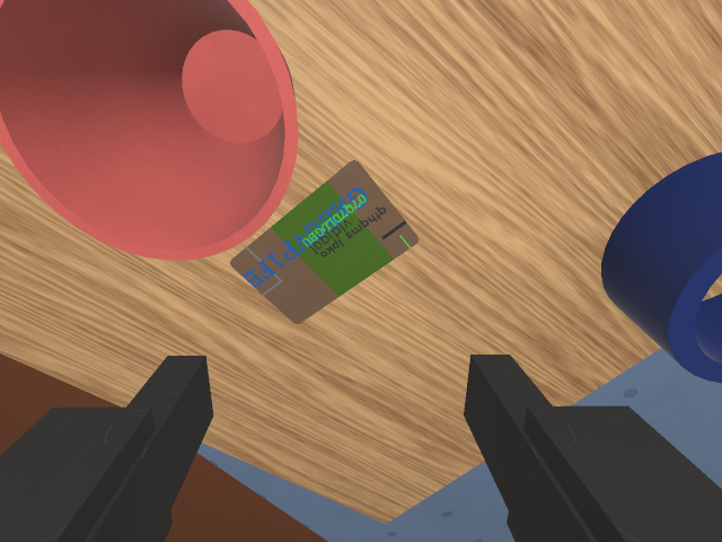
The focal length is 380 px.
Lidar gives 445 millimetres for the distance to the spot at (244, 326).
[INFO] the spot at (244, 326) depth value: 445 millimetres.
